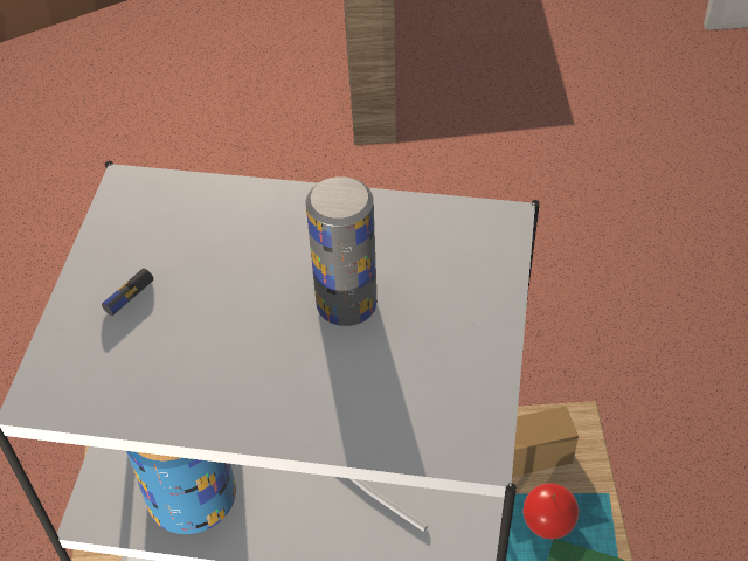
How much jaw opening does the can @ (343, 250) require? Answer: Approximately 5.1 cm.
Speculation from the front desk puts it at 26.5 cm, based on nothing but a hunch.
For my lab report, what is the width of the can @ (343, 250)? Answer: Approximately 5.1 cm.
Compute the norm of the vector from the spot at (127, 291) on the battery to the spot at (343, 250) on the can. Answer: Approximately 21.4 cm.
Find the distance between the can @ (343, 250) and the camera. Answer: Approximately 87.3 cm.
